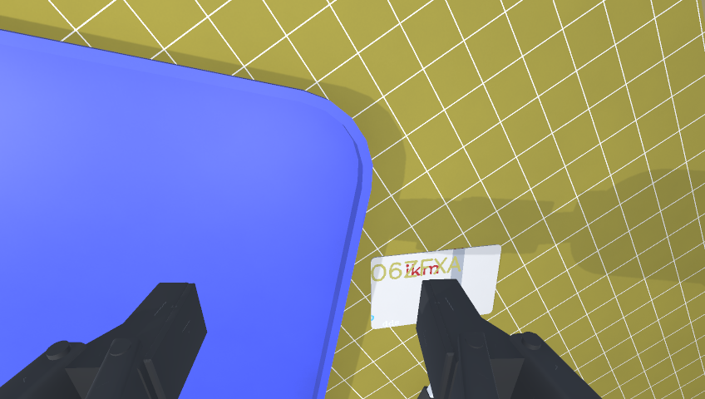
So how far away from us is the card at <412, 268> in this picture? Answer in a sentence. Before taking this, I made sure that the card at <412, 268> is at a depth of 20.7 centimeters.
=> Seen from the camera, the card at <412, 268> lies at a depth of 20.7 centimeters.
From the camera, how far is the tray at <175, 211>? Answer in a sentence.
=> The tray at <175, 211> sits 17 centimeters from the camera.
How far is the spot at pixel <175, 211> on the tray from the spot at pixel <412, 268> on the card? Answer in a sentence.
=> Between the spot at pixel <175, 211> on the tray and the spot at pixel <412, 268> on the card, the distance is 13.7 centimeters.
